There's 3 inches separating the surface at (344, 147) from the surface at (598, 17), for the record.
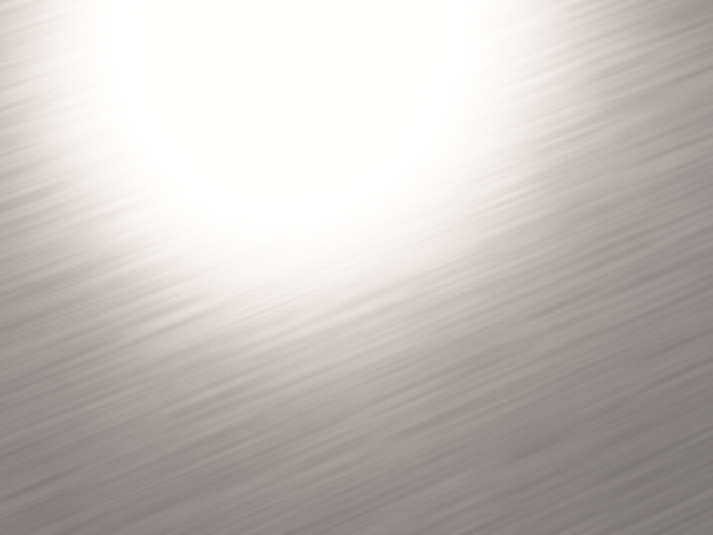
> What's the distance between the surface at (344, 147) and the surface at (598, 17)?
It comes to 3 inches.
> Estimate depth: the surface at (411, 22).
It's 11.6 inches away.
